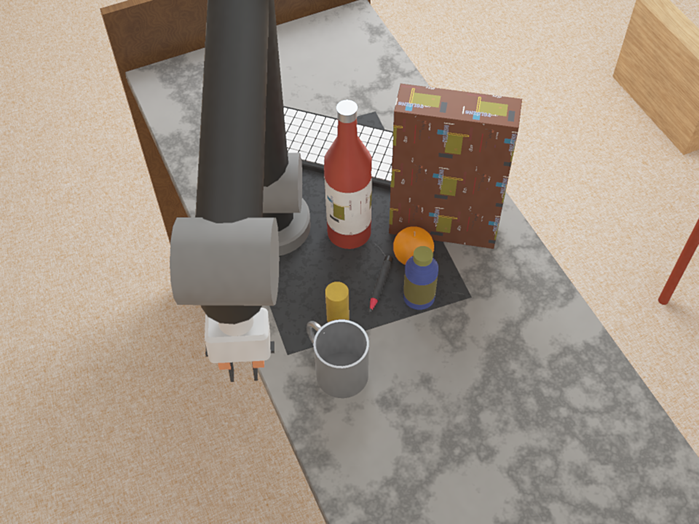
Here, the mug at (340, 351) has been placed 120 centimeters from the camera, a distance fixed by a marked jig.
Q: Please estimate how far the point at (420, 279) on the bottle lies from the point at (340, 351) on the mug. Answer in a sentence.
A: I get 14.6 centimeters.
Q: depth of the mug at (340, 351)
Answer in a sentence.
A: That's 120 centimeters.
